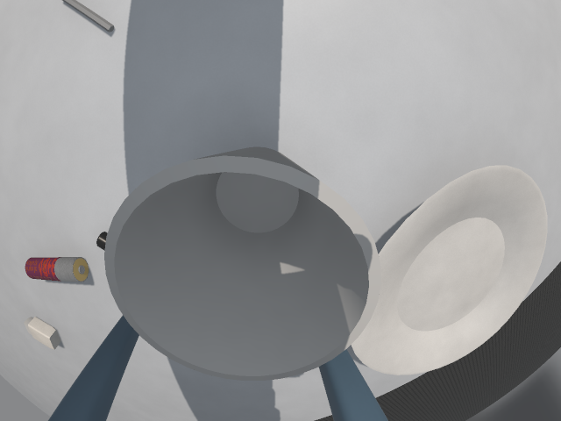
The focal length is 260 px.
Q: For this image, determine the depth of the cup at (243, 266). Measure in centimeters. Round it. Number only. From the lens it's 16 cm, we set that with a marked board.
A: 16
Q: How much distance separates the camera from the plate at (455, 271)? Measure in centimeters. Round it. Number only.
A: 21
